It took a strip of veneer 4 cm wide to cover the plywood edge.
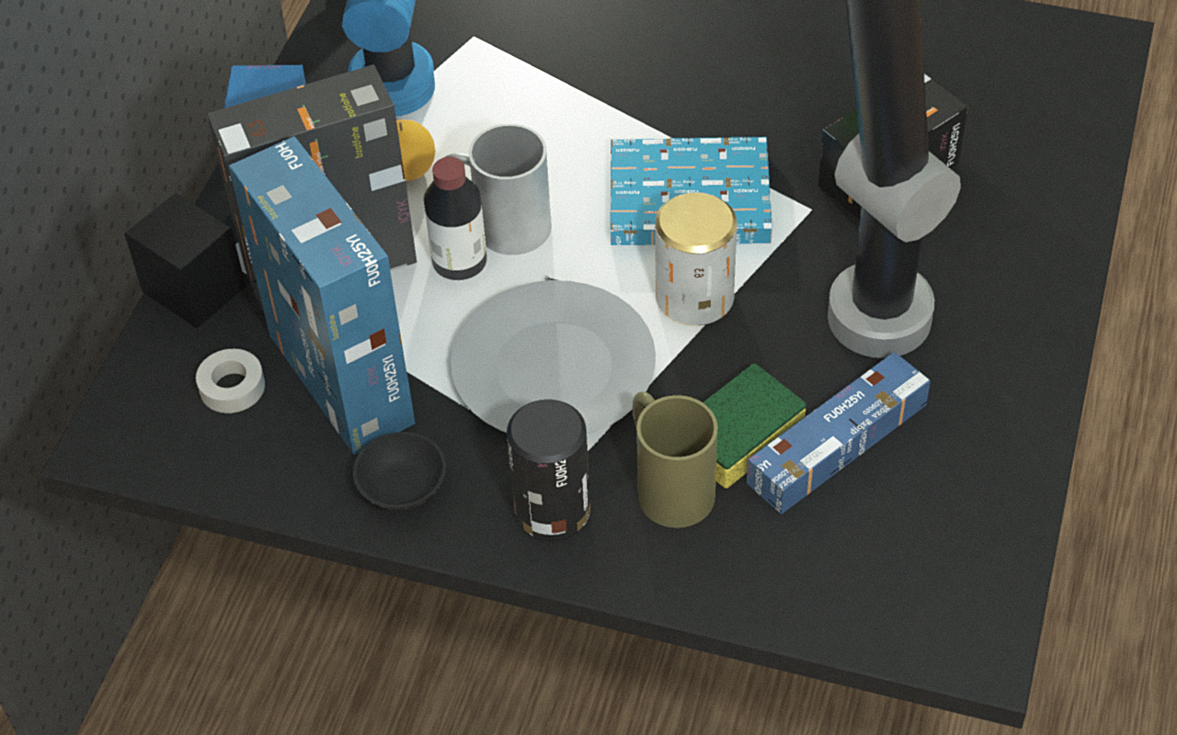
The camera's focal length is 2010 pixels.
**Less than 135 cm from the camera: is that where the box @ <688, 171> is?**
No.

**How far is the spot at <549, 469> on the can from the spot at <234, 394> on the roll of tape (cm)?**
34 cm.

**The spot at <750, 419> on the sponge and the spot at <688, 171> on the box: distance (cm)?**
32 cm.

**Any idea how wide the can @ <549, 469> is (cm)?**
6 cm.

